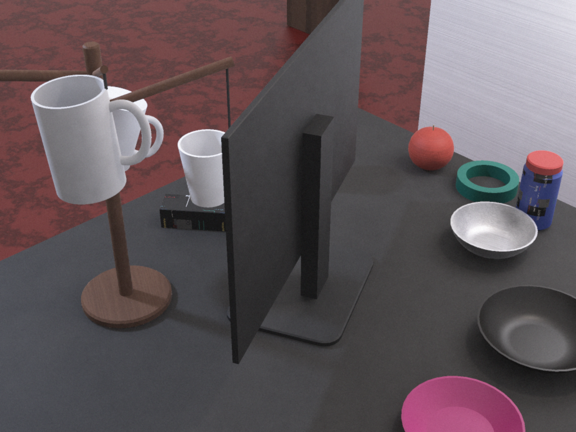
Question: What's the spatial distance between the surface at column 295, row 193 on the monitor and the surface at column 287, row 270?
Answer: It's about 11.1cm.

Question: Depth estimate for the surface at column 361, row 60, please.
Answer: Its depth is about 368.5cm.

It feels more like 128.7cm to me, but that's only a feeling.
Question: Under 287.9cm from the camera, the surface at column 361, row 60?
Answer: no

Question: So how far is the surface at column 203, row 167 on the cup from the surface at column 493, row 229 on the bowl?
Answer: approx 52.7cm

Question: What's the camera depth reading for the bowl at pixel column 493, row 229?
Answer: About 135.2cm from the camera.

